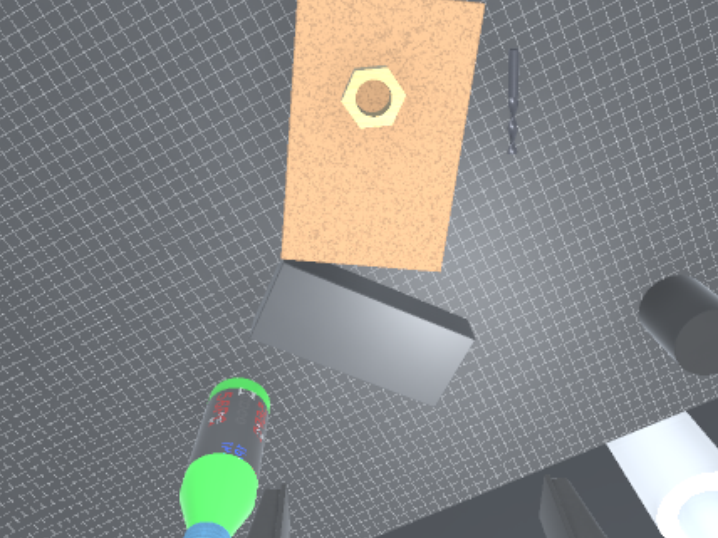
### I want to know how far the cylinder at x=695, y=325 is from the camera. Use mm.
461 mm from the camera.

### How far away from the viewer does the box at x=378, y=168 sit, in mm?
Its depth is about 394 mm.

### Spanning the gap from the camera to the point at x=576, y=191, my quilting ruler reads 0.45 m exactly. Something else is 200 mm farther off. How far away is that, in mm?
It works out to 650 mm.

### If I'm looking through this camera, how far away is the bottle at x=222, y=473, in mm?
The depth is 402 mm.

